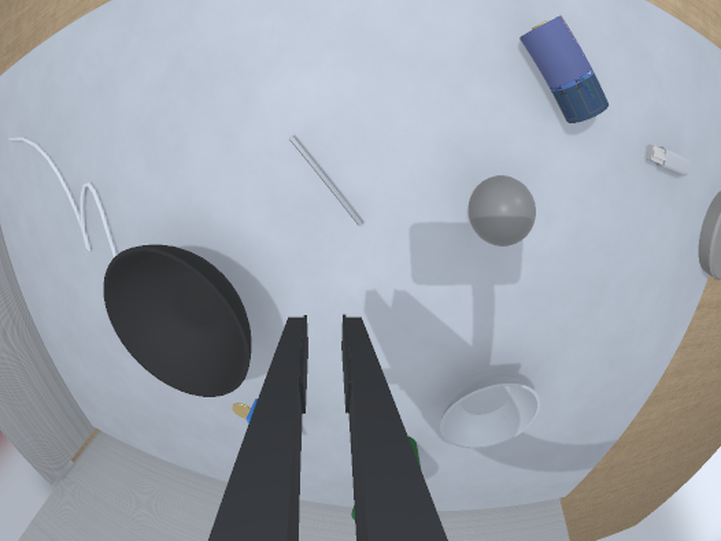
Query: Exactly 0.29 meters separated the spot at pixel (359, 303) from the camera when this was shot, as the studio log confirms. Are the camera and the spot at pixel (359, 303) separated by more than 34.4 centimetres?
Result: no
